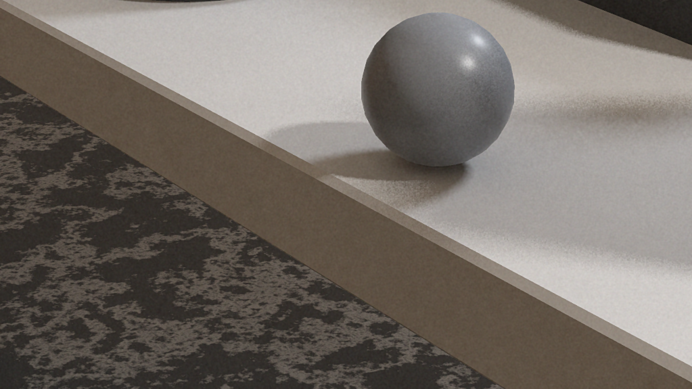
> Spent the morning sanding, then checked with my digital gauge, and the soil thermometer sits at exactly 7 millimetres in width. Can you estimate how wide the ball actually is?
39 millimetres
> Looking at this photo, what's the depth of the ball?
392 millimetres
